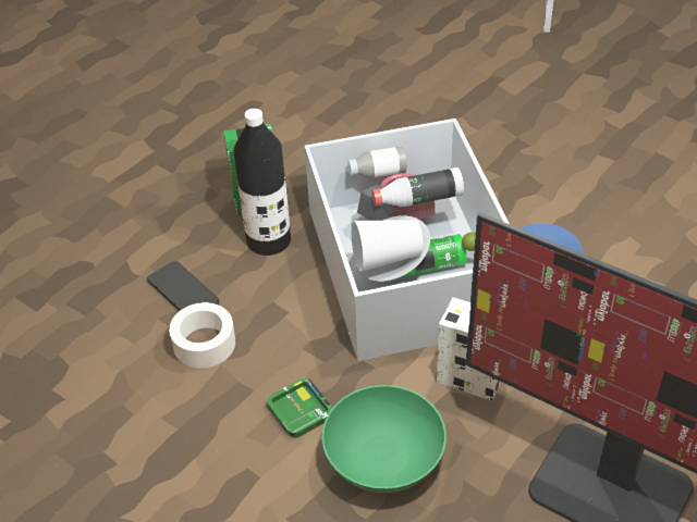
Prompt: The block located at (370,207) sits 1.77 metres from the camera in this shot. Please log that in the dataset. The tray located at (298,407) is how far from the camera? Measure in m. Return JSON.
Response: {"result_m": 1.6}

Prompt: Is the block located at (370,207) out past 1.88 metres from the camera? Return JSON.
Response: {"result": false}

